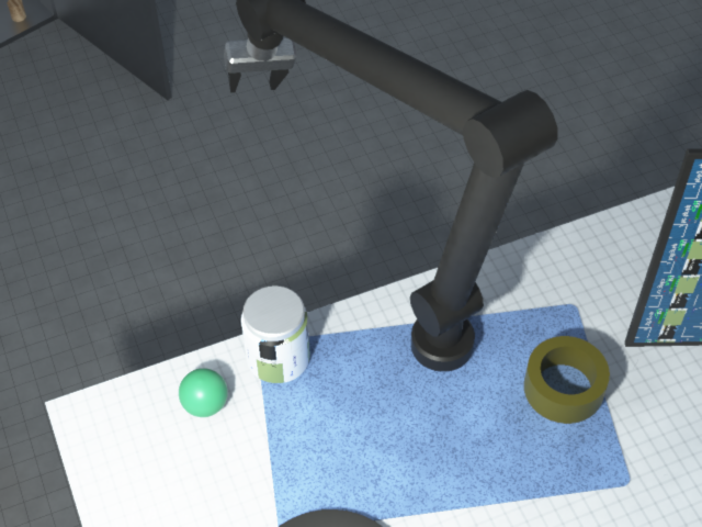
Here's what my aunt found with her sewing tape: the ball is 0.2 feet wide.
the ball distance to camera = 4.9 feet.
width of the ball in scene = 0.2 feet.
